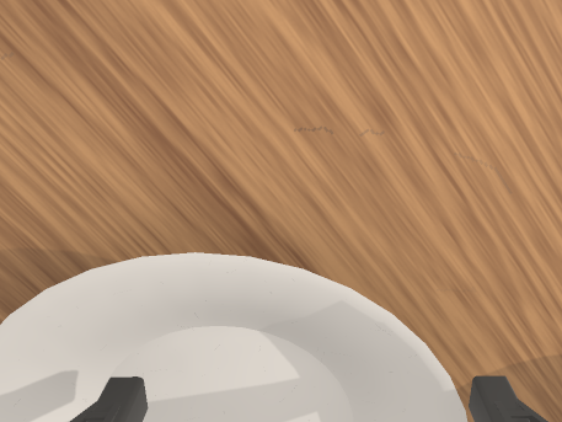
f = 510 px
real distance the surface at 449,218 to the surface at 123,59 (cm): 8.9
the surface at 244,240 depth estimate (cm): 13.6
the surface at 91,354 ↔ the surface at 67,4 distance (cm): 8.9
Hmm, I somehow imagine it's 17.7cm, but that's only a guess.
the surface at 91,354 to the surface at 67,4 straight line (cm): 8.9
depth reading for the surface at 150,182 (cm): 13.1
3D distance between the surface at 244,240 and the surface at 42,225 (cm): 5.3
